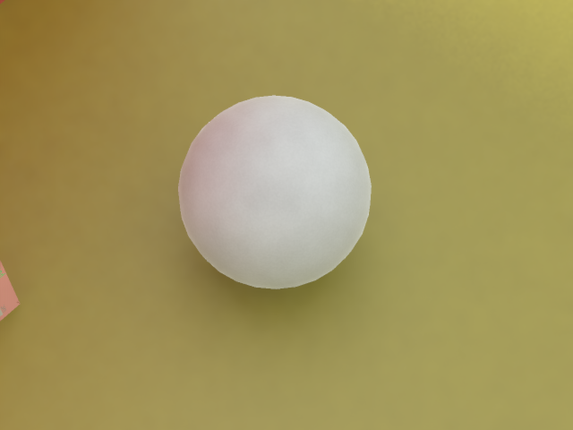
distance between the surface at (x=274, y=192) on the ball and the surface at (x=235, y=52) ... 11.9 centimeters
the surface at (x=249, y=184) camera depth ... 41.9 centimeters
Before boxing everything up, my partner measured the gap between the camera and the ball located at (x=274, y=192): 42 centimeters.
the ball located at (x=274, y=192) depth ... 42 centimeters
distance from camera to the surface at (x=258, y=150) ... 42.3 centimeters
